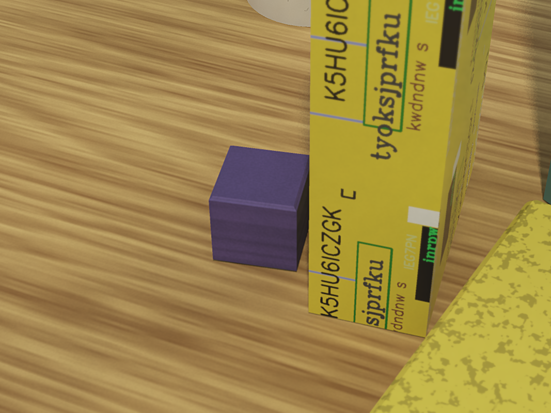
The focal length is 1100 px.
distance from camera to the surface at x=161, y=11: 18.4 inches
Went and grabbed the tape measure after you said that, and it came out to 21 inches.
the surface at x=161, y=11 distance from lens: 21 inches
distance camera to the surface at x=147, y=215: 16.6 inches
